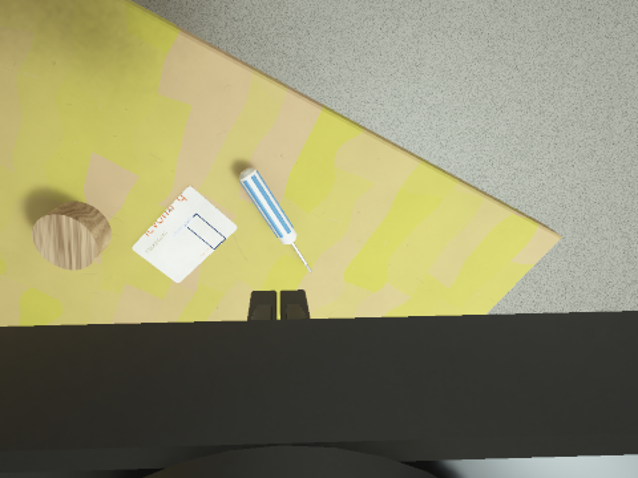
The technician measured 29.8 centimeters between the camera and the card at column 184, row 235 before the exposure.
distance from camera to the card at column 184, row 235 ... 29.8 centimeters
